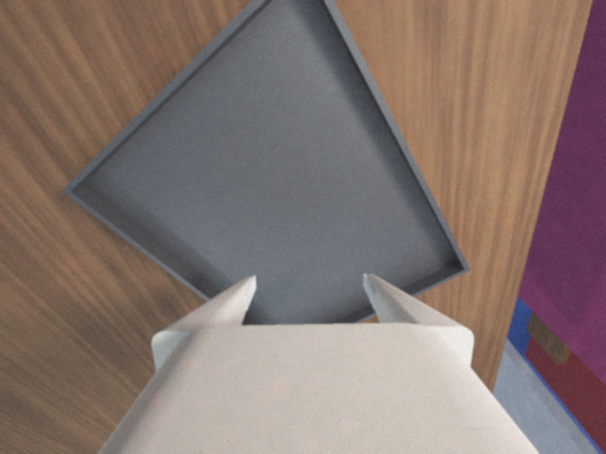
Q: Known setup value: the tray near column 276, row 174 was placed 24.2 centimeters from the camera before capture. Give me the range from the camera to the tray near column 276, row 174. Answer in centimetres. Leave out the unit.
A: 24.2
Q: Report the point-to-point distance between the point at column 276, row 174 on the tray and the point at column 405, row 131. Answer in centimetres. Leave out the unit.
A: 12
